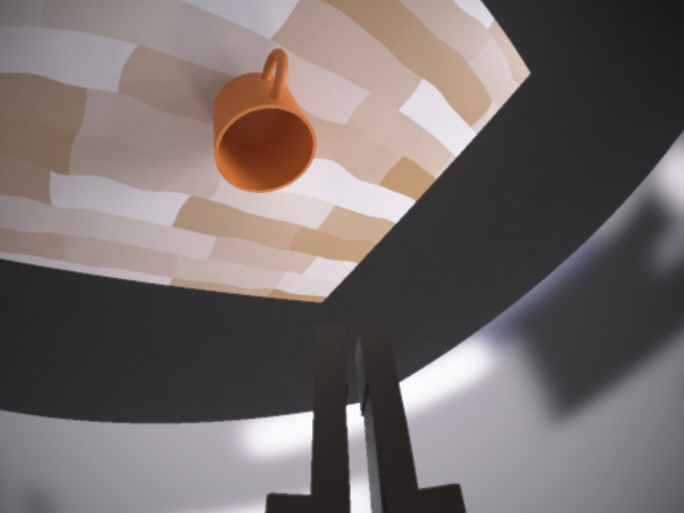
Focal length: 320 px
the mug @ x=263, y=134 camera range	0.321 m.
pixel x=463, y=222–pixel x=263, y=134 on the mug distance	1.875 m.
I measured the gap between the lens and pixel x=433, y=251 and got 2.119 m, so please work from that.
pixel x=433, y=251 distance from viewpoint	2.119 m.
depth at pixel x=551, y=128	1.521 m.
